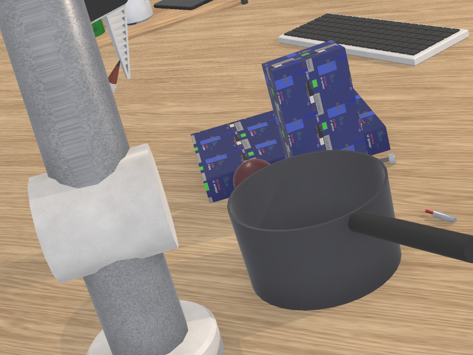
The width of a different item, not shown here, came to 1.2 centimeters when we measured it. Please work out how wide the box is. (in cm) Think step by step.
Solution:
Depth ≈ 104.3 cm
Edge pixels: (274, 112), (355, 95)
Size in the image = √((355 − 274)² + (112 − 95)²) = 83 px
Focal length ≈ 900 px
Actual size = depth × size in the image ÷ focal length = 104.3 × 83 ÷ 900 = 9.6 cm
